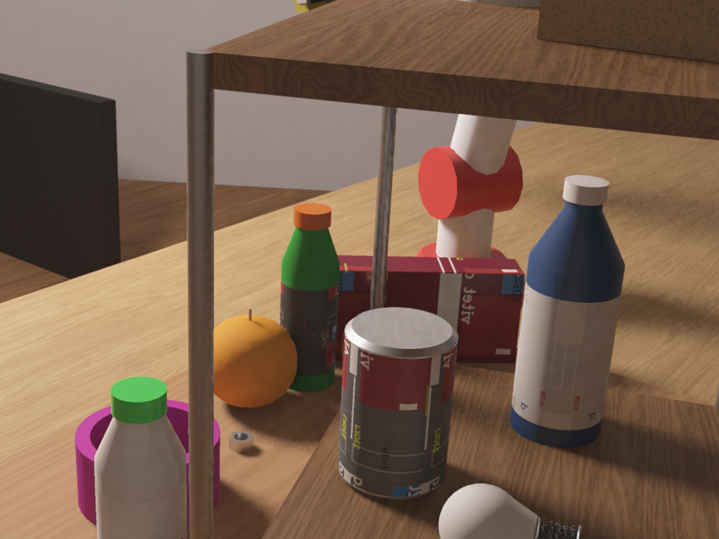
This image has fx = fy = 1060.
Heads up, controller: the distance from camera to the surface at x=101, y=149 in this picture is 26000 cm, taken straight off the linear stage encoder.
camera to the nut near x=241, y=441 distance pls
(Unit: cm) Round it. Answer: about 77 cm
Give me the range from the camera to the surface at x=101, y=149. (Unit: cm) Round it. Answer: I think there's been a mix-up: it looks like 293 cm, not 26000 cm.
